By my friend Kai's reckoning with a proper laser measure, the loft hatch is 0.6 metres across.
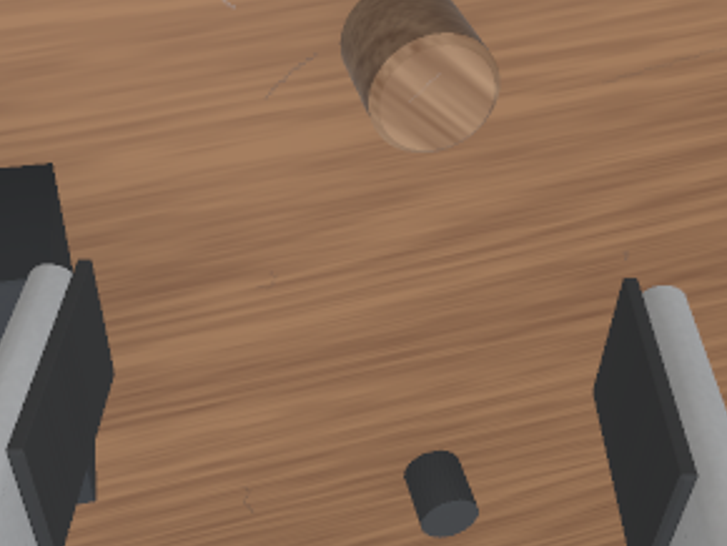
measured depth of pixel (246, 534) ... 0.25 metres
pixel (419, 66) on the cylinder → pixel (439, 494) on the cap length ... 0.13 metres
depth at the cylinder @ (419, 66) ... 0.15 metres
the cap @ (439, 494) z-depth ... 0.24 metres
